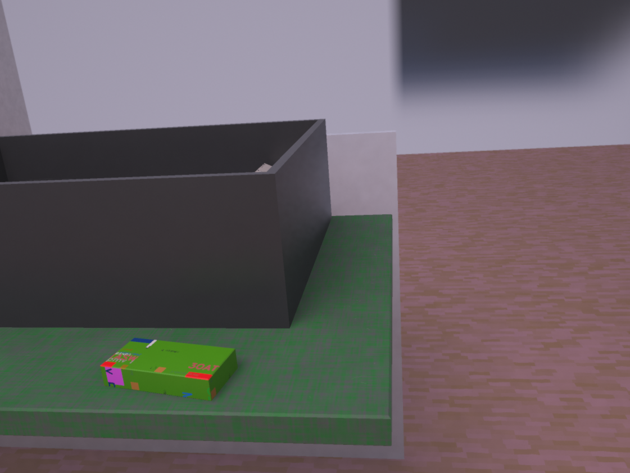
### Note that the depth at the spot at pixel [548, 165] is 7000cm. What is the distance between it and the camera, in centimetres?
About 433.7cm, going by the photo. Is 7000cm a typo?

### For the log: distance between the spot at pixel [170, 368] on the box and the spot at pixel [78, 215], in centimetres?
~20.8cm.

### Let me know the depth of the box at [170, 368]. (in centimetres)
~50.6cm.

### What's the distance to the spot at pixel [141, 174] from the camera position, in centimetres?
~99.5cm.

